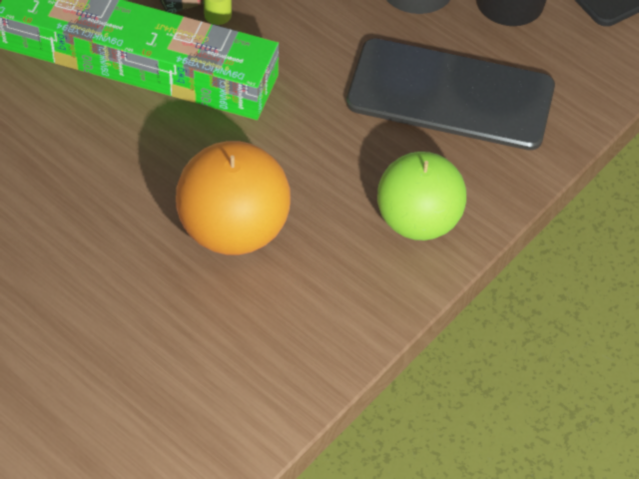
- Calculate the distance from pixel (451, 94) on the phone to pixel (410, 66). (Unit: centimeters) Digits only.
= 4
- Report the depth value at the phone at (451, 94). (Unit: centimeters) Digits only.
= 125.5
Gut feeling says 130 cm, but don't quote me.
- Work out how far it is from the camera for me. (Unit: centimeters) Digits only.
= 125.5
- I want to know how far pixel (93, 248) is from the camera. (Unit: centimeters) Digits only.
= 117.5
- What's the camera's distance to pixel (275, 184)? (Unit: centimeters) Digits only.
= 113.6
